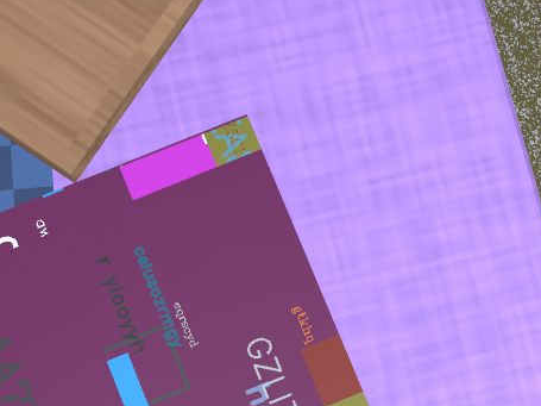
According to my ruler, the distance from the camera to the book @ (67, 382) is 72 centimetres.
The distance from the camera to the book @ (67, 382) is 72 centimetres.
